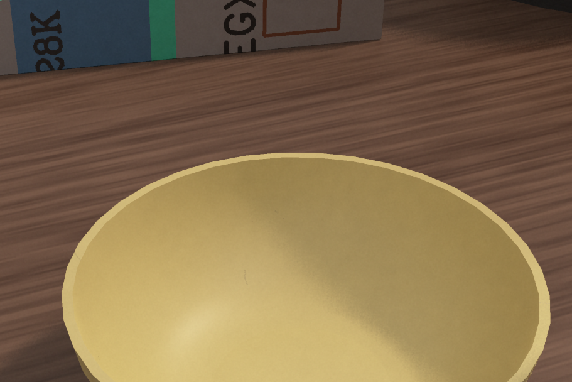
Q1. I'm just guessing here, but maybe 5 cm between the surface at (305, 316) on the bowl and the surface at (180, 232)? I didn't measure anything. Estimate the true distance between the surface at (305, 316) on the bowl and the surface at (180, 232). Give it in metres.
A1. roughly 0.049 metres

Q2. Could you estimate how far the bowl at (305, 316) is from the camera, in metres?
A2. roughly 0.407 metres

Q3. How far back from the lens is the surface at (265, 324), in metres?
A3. roughly 0.403 metres

